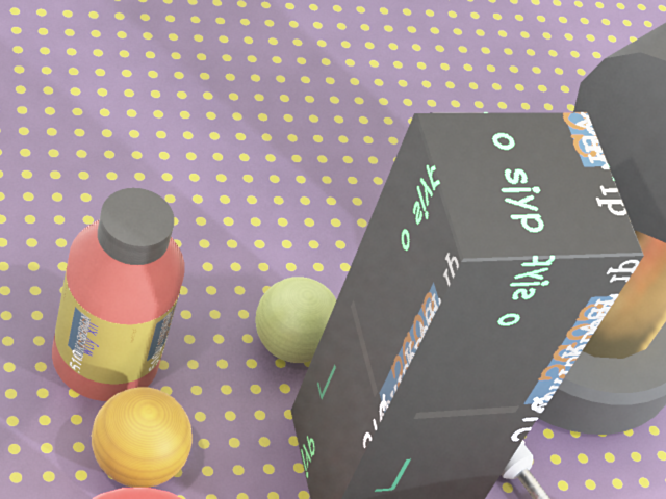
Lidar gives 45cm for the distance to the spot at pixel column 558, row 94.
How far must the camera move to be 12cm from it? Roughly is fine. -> 33cm
